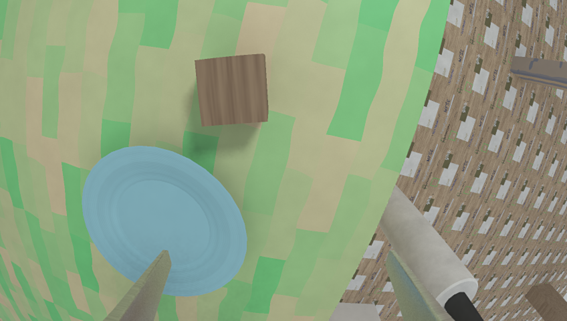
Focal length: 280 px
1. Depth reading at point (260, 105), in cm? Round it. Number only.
19
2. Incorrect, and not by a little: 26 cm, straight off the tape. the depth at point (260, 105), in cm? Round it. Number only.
26
